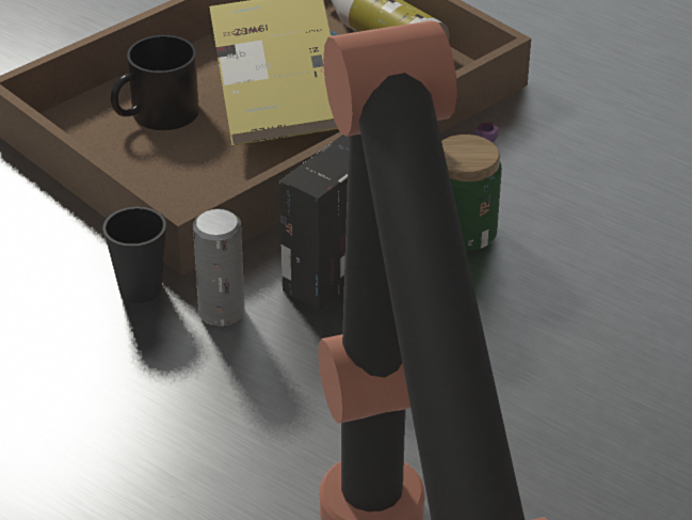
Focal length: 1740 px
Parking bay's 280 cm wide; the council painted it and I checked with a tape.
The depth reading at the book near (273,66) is 224 cm.
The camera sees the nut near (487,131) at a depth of 228 cm.
